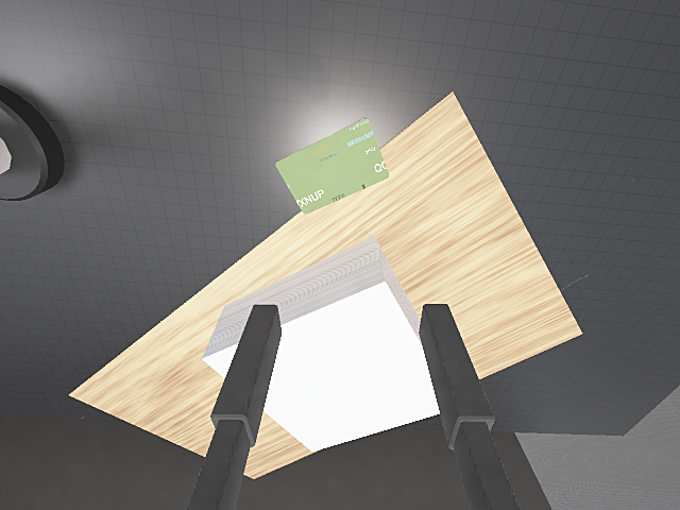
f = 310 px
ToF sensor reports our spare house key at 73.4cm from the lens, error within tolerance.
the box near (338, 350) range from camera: 28.5cm
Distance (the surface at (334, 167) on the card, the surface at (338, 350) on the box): 16.4cm
